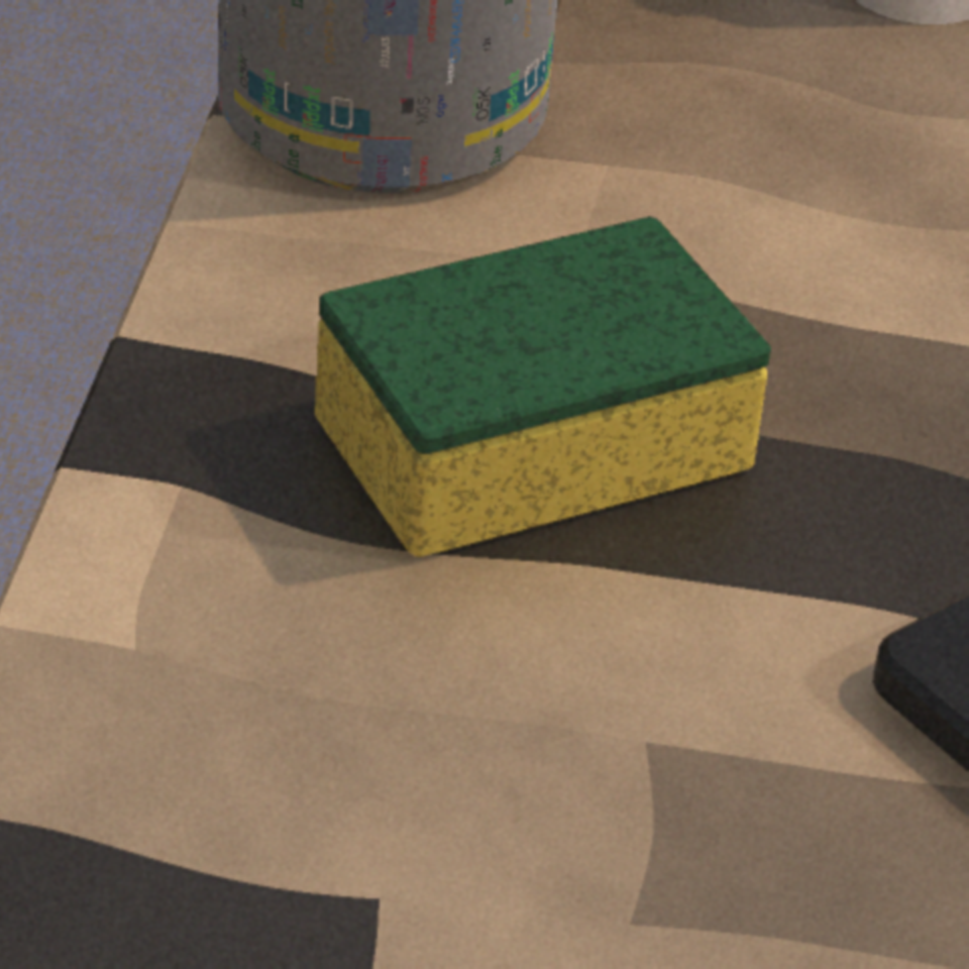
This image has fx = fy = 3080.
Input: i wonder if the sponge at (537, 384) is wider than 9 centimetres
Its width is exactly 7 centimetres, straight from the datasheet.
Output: no
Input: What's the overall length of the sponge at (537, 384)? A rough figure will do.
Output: 11 centimetres
